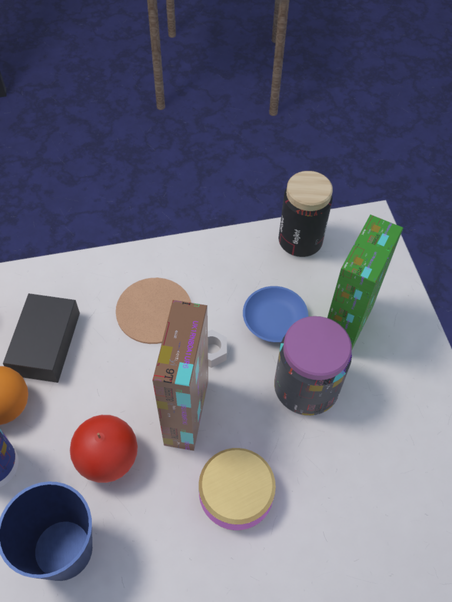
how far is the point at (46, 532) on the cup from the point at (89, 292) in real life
31.5 cm
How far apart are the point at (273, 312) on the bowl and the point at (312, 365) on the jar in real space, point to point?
17.2 cm
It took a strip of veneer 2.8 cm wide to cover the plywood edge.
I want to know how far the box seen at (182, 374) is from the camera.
65.4 cm
